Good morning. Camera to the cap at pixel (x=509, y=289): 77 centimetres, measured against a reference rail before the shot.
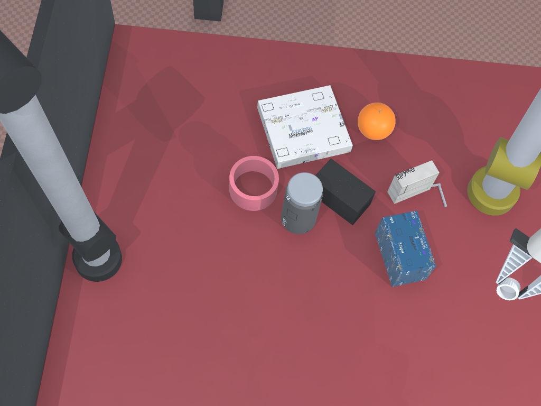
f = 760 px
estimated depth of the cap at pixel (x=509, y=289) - 77 centimetres.
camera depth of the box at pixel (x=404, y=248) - 99 centimetres.
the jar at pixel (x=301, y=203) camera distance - 96 centimetres.
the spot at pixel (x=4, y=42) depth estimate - 59 centimetres.
